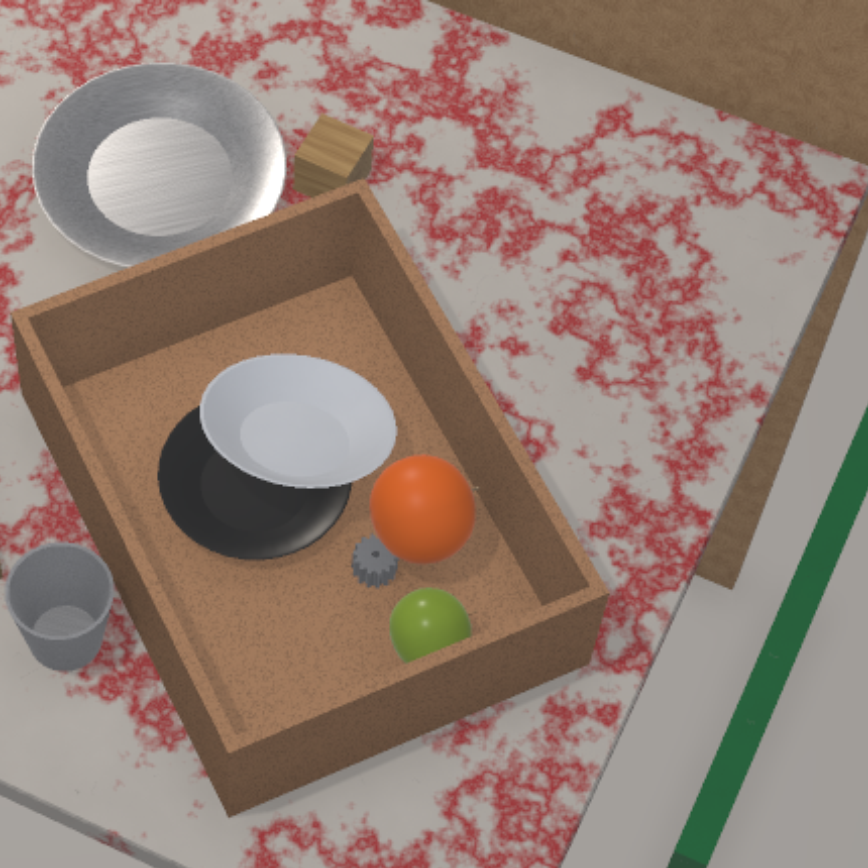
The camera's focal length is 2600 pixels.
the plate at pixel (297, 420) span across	0.15 meters
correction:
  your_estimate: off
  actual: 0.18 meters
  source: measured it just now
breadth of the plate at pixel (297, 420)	0.18 meters
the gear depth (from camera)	2.35 meters
